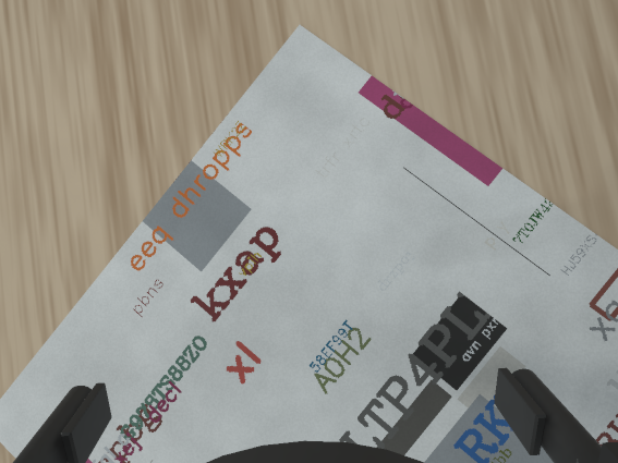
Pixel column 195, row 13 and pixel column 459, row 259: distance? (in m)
0.148 m

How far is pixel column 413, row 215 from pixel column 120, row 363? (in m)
0.13 m

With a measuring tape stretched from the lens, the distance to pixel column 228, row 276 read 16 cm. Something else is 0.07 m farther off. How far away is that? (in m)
0.23 m

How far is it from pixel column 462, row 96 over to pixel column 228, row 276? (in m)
0.113 m

